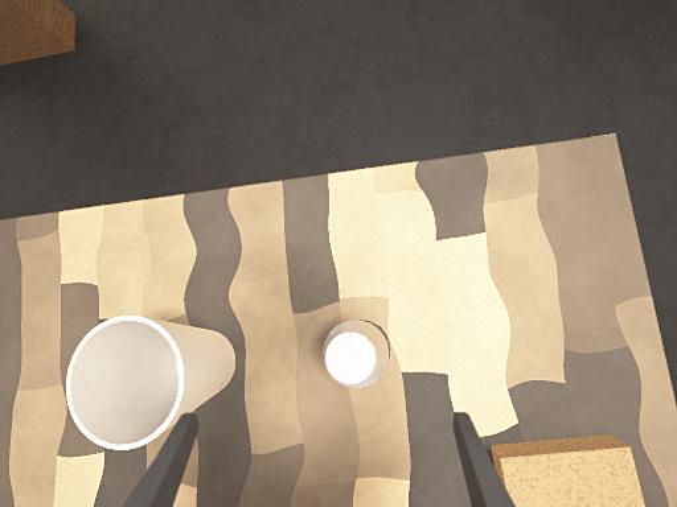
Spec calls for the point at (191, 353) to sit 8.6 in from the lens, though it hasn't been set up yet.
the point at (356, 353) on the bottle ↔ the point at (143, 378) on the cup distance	7.1 in
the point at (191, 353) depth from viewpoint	10.2 in
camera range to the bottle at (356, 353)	9.4 in
